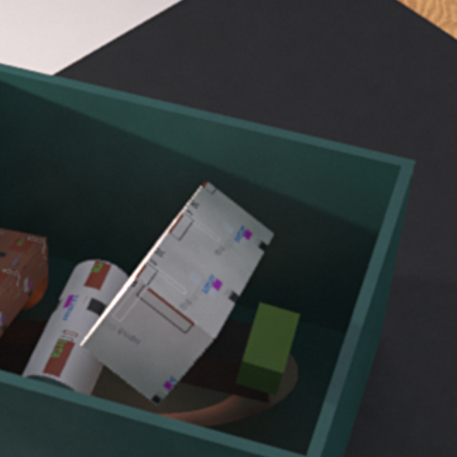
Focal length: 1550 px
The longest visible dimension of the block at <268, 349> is 6.4 cm.
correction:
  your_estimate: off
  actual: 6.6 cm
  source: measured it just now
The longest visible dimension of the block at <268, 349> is 6.6 cm.
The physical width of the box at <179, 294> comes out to 7.3 cm.
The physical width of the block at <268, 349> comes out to 3.3 cm.
